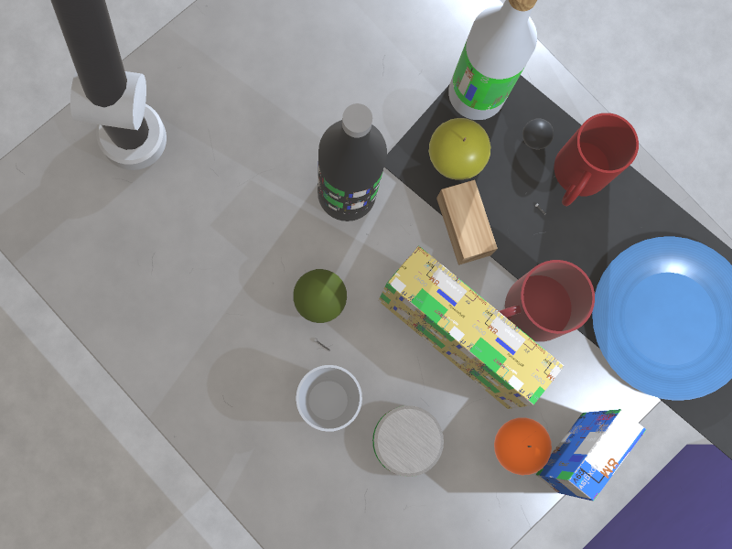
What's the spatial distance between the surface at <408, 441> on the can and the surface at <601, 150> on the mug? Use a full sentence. The 3D distance between the surface at <408, 441> on the can and the surface at <601, 150> on the mug comes to 458 mm.
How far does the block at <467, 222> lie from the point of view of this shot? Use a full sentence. The distance from the camera to the block at <467, 222> is 1220 mm.
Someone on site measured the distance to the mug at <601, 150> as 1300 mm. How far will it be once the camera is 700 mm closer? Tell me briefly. It works out to 600 mm.
